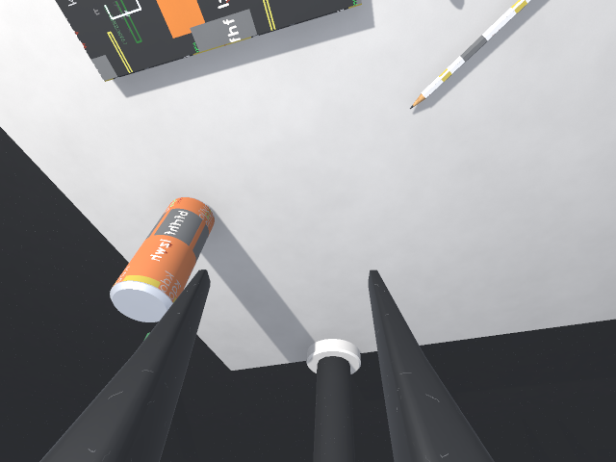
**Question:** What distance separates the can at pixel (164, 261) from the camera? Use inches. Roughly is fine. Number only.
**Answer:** 11

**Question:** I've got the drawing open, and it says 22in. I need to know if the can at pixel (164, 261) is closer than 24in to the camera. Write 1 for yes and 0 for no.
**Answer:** 1

